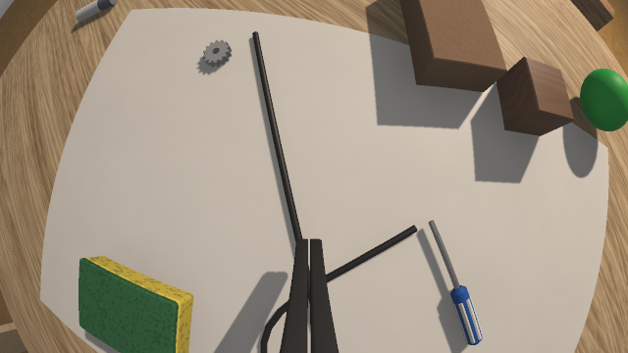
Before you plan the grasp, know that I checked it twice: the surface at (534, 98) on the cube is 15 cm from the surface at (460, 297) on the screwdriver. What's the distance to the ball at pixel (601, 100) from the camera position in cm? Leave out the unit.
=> 14.3
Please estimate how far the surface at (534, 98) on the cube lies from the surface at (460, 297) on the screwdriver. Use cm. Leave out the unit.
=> 15
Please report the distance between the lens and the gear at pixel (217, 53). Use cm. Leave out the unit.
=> 19.2
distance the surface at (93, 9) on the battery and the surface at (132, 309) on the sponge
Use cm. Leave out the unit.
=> 34.6
